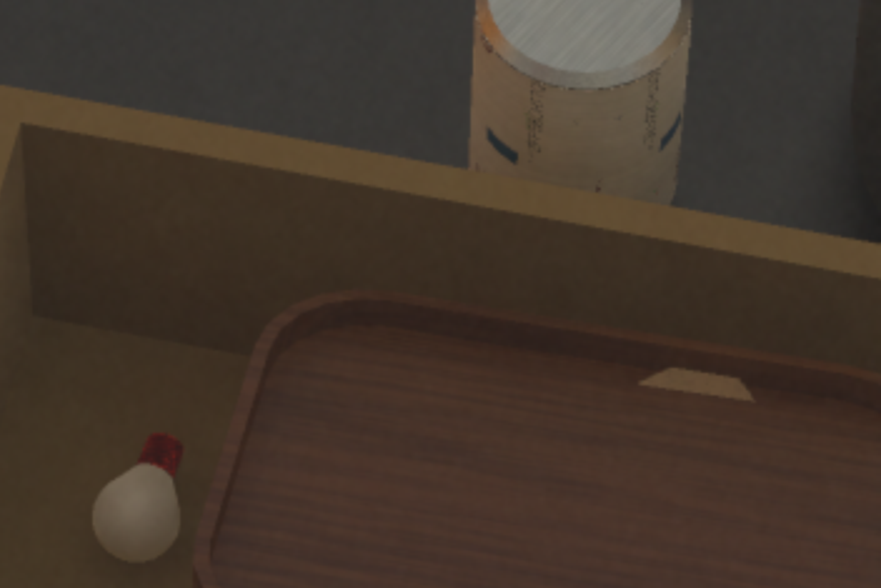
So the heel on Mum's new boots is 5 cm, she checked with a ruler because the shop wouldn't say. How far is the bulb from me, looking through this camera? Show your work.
True span ≈ 2.6 cm
Edge pixels: (102, 494), (177, 499)
Span in the image = √((177 − 102)² + (499 − 494)²) = 75 px
Focal length ≈ 6290 px
Depth = focal length × true span ÷ span in the image = 6290 × 2.6 ÷ 75 = 218.1 cm
